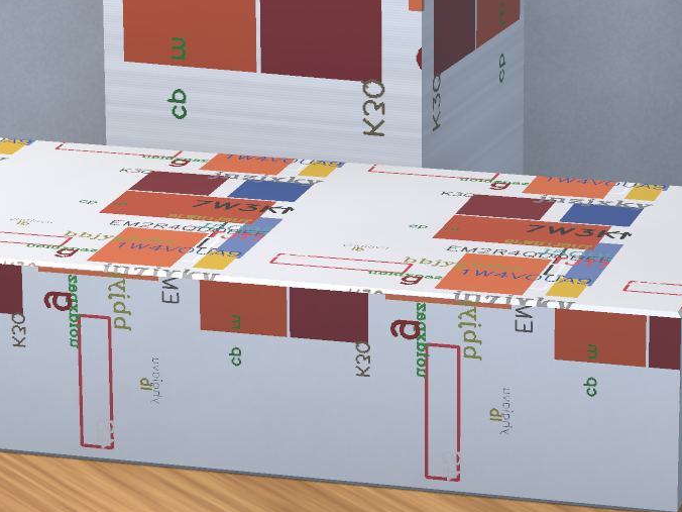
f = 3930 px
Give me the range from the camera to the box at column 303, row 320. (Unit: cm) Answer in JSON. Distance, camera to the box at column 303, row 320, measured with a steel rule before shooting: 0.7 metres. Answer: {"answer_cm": 70}
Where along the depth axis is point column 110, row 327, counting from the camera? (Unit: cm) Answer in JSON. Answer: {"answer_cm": 71.1}
